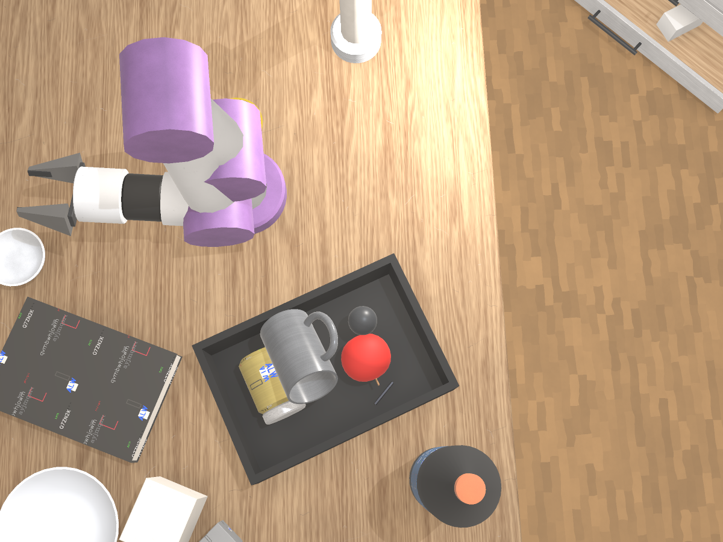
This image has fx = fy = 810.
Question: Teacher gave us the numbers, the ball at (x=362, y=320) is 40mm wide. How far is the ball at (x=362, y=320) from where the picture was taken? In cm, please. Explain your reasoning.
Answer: Physical span ~ 4.0 cm (given)
Endpoints: (352, 330), (372, 310)
Span in pixels = sqrt((372 - 352)**2 + (330 - 310)**2) = 28 px
Depth = focal length * physical span / span in pixels = 810 * 4.0 / 28 = 115.7 cm
